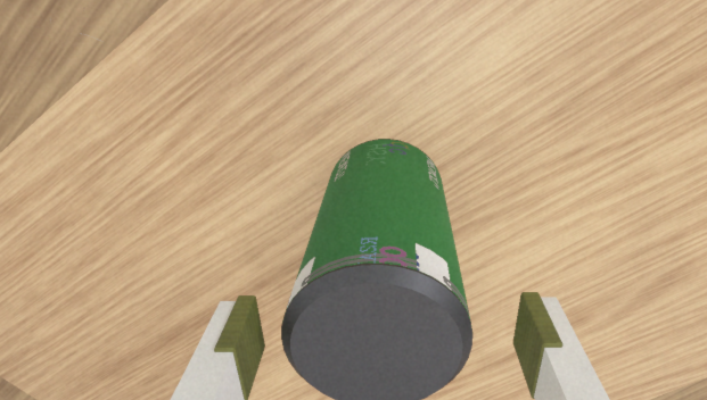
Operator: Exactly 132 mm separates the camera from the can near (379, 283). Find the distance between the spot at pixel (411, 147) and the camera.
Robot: The camera is 229 mm from the spot at pixel (411, 147).
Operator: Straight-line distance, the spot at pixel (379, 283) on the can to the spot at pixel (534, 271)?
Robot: I get 177 mm.
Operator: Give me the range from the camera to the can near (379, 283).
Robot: Depth: 132 mm.
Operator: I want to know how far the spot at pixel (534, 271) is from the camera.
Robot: That's 270 mm.
